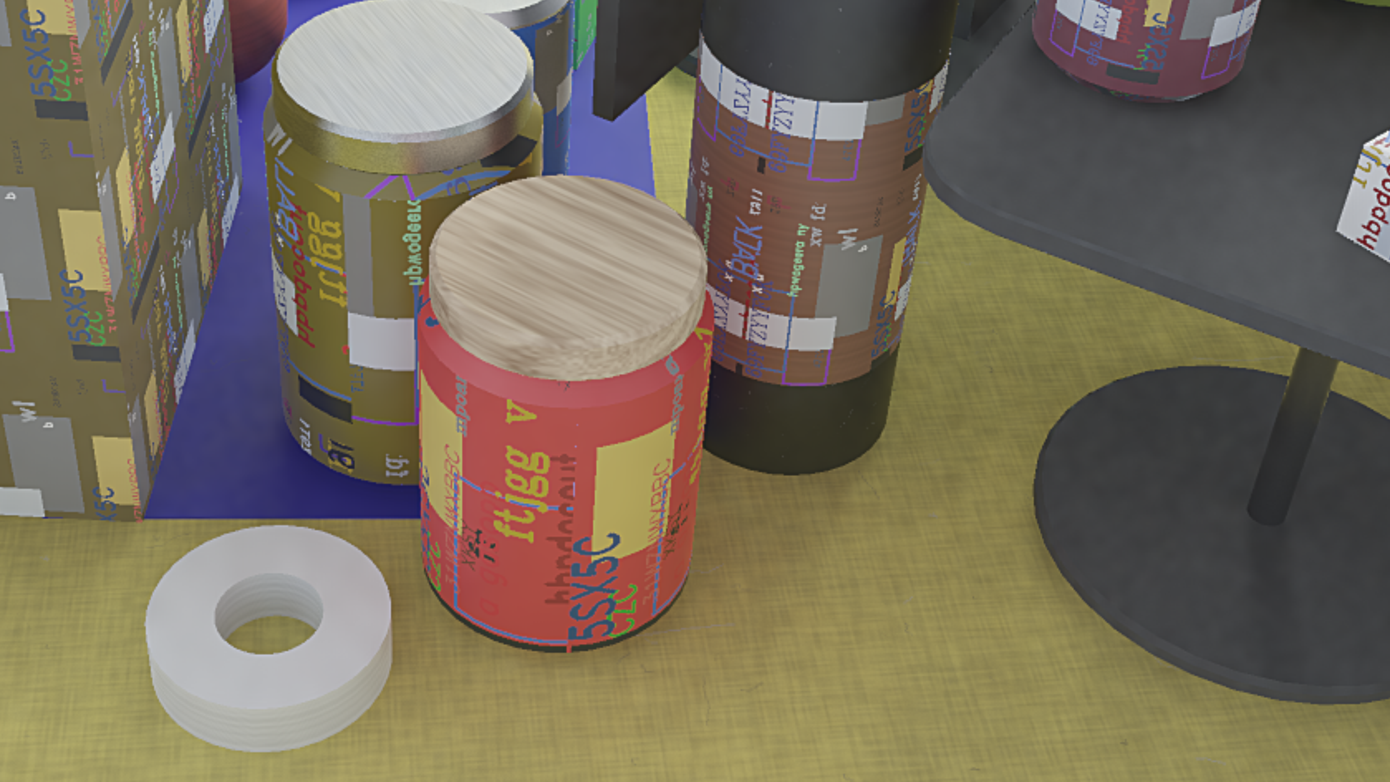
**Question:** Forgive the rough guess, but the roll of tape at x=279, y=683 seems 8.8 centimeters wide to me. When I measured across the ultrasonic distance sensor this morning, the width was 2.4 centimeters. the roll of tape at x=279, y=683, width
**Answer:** 7.1 centimeters.

